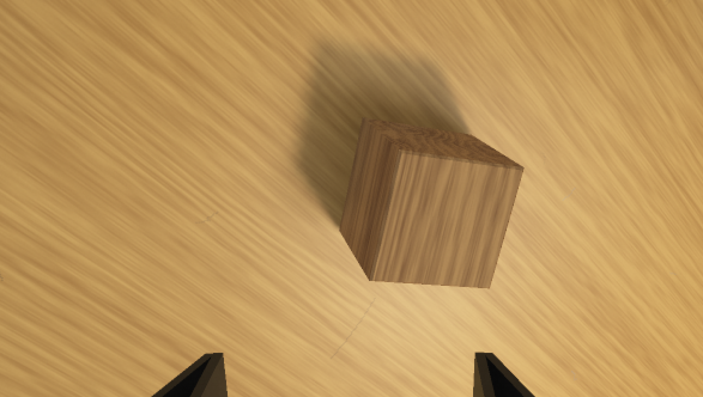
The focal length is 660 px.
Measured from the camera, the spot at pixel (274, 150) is 0.249 metres away.
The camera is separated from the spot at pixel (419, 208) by 0.219 metres.
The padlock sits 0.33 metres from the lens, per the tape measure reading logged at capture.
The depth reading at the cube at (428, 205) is 0.22 metres.
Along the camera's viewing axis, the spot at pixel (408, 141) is 0.227 metres out.
